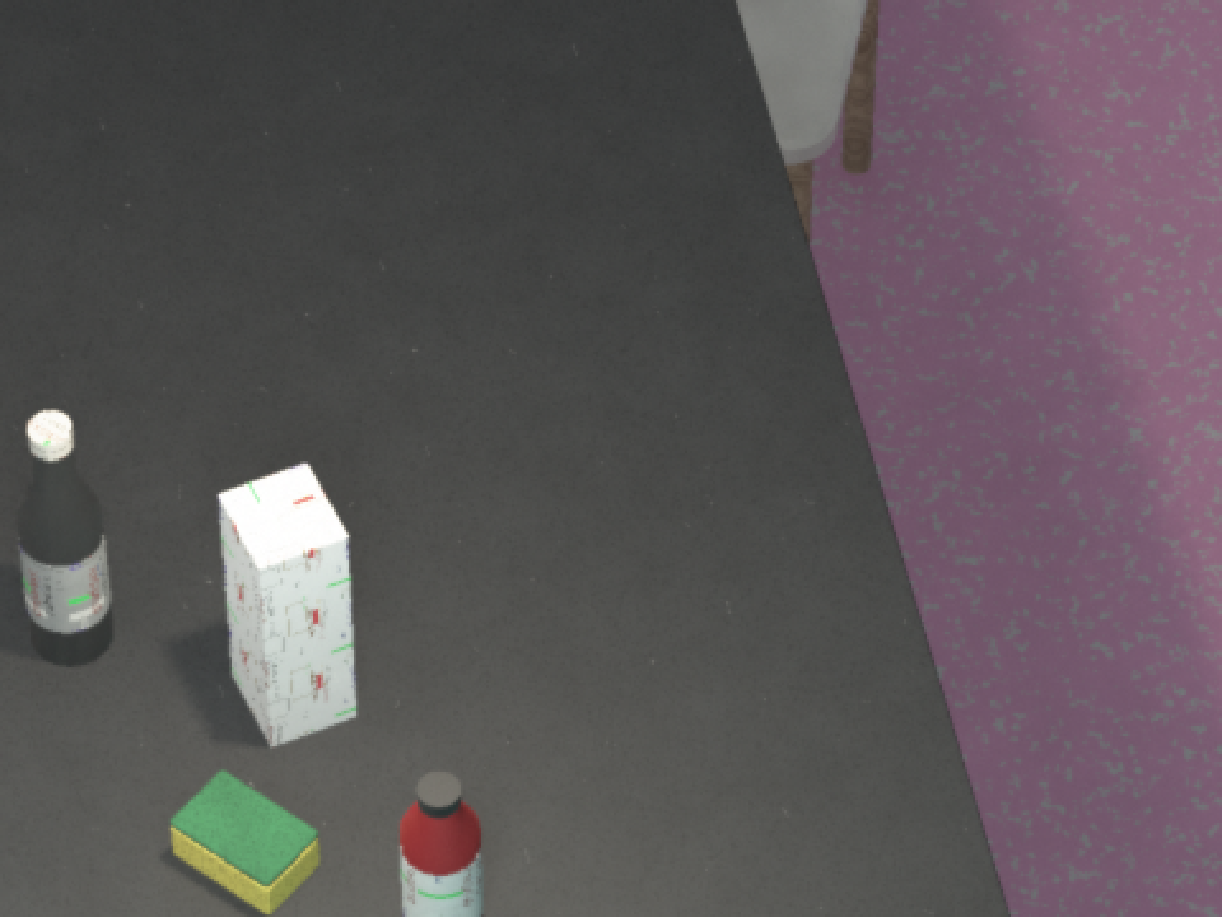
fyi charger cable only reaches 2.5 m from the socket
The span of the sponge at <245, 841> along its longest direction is 0.1 m.
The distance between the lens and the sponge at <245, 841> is 4.3 m.
